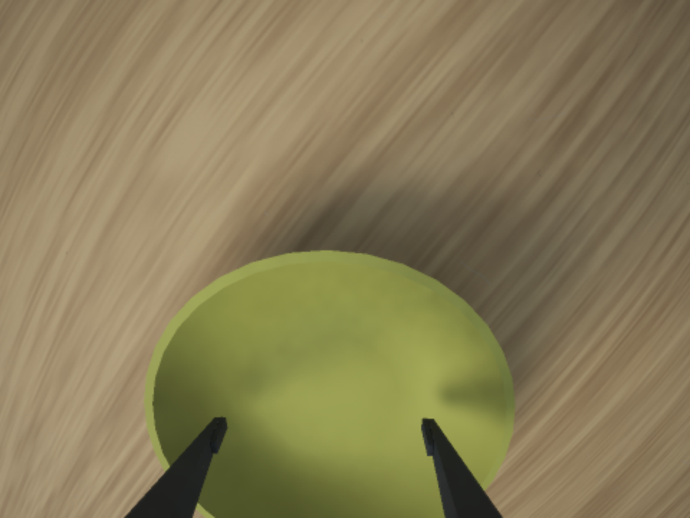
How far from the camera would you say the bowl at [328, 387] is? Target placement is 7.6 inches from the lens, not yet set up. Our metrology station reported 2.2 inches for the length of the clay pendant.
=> approximately 6.3 inches
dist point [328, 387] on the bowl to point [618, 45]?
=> approximately 6.4 inches
